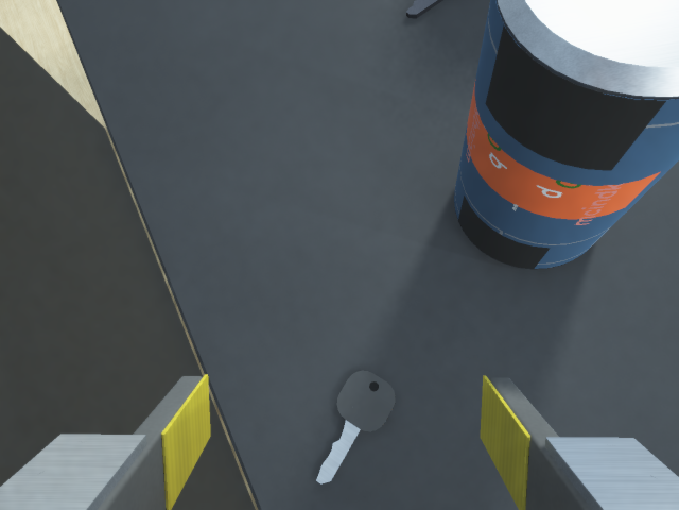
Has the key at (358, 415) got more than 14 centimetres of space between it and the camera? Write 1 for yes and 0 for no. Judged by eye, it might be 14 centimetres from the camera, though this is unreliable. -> 1
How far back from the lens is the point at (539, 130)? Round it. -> 12 centimetres
